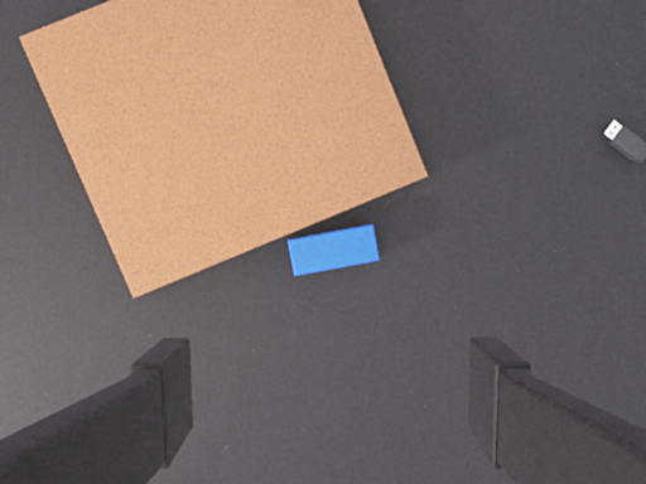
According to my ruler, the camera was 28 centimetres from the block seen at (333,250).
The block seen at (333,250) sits 28 centimetres from the camera.
